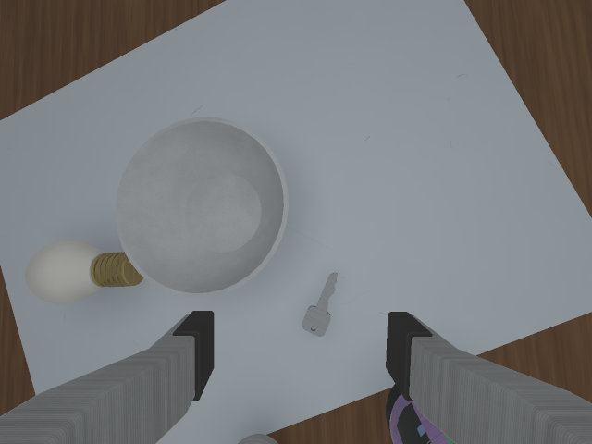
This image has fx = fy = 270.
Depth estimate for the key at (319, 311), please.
20.4 centimetres.
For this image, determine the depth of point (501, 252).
19.5 centimetres.
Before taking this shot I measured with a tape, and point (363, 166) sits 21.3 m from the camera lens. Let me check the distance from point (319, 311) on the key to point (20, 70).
35.7 centimetres.
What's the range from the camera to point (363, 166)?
About 21.3 centimetres, going by the photo. Is 21.3 m a typo?
